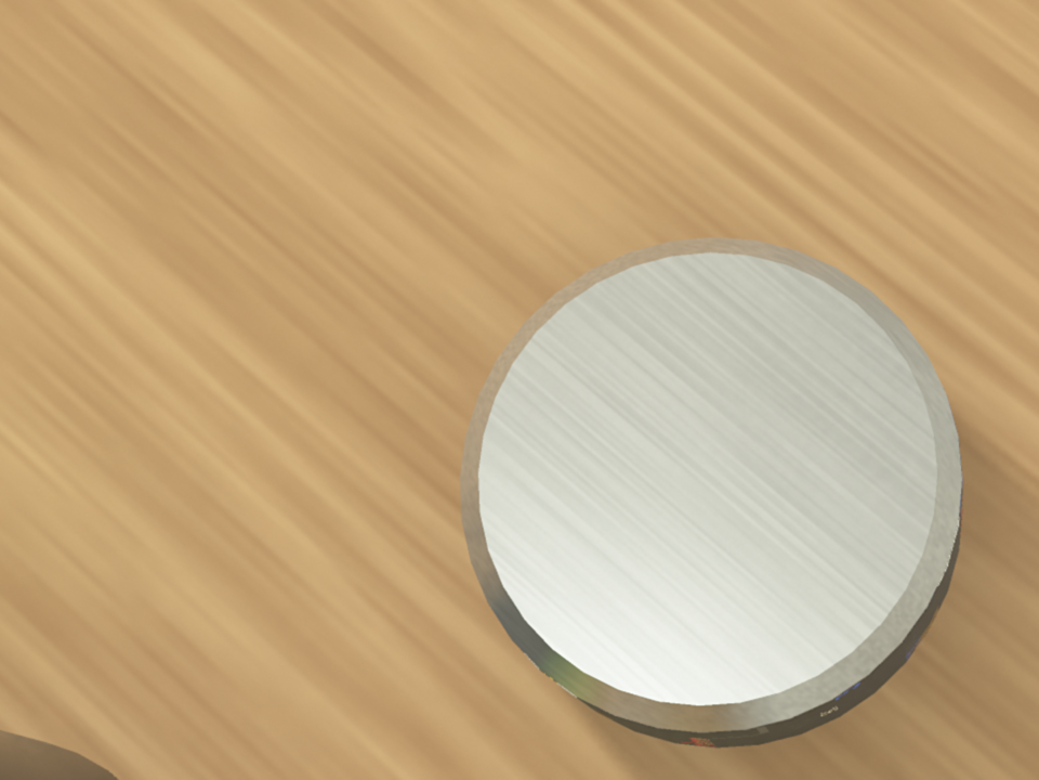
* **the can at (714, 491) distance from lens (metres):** 0.402
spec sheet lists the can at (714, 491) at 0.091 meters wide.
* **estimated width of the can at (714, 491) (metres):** 0.091
